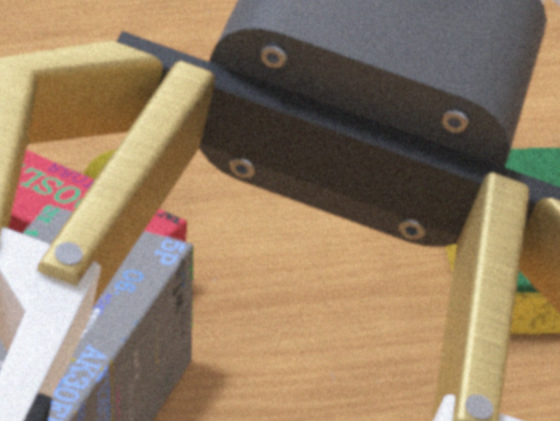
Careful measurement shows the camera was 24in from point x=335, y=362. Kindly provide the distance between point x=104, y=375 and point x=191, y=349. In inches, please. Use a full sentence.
Point x=104, y=375 and point x=191, y=349 are 3.1in apart.
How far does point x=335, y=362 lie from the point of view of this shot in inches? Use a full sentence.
The scene depth at point x=335, y=362 is 24in.
